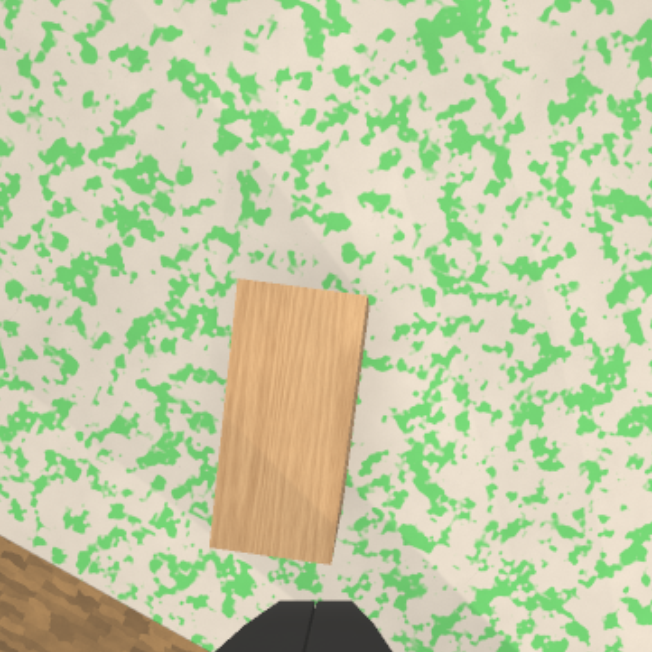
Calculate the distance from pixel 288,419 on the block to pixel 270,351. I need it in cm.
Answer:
About 2.9 cm
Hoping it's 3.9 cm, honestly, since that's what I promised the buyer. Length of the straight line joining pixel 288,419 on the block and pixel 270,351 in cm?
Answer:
About 2.9 cm
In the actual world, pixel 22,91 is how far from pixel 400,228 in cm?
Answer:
About 21.5 cm
